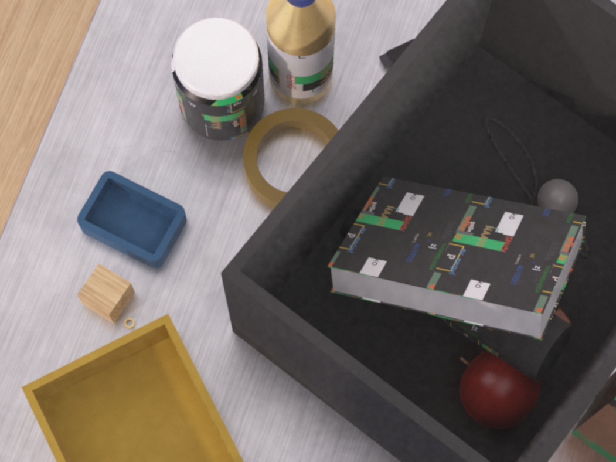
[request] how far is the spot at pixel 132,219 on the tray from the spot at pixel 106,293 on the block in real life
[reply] The Euclidean distance from the spot at pixel 106,293 on the block to the spot at pixel 132,219 on the tray measures 0.09 metres.
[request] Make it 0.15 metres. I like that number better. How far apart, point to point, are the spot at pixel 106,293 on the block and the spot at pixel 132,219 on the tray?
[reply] Straight-line distance, the spot at pixel 106,293 on the block to the spot at pixel 132,219 on the tray: 0.09 metres.
